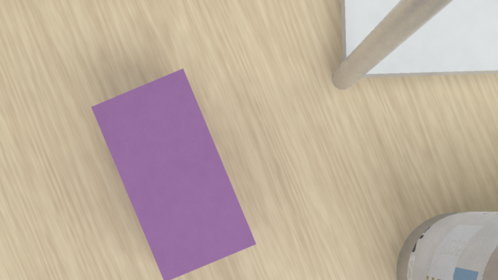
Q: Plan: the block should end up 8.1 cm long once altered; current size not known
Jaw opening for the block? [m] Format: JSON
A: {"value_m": 0.034}
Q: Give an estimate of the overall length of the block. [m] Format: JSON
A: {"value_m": 0.065}
